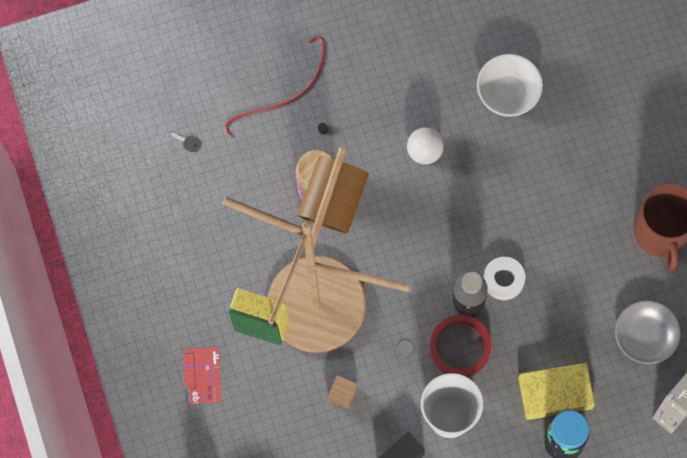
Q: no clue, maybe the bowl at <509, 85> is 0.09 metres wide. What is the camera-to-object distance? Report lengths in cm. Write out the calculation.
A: Real span ≈ 9.9 cm
Endpoints: (487, 107), (532, 63)
Apparent span = √((532 − 487)² + (107 − 63)²) = 63 px
Focal length ≈ 2060 px
Distance from the camera = focal length × real span / apparent span = 2060 × 9.9 / 63 = 323.7 cm
